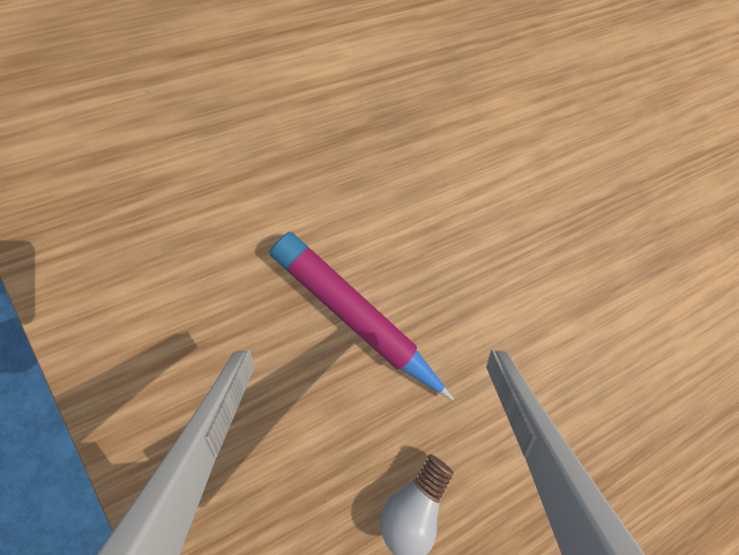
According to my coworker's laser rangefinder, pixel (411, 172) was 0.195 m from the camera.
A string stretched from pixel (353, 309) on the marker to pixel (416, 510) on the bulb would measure 0.107 m.
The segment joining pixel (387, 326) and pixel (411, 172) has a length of 0.099 m.
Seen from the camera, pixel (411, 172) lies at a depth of 0.195 m.
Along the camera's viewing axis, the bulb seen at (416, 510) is 0.156 m out.
